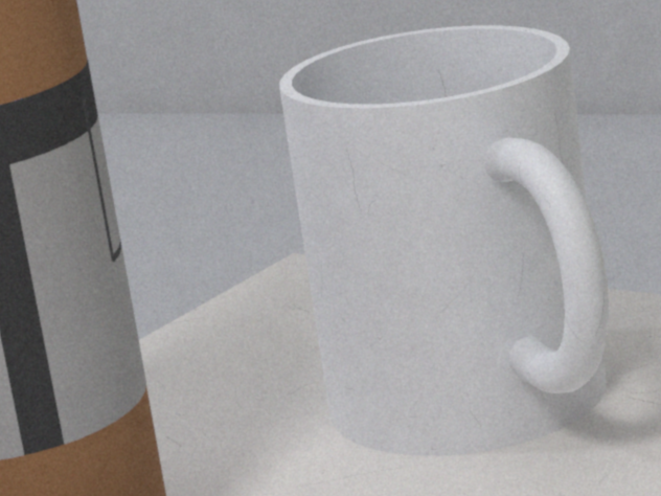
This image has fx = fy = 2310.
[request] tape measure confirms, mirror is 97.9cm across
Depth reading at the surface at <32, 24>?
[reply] I'd say 47.1cm.
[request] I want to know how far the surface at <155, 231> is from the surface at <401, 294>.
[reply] About 277.8cm, straight-line.
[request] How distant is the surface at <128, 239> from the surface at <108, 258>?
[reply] Looks like 281.1cm.
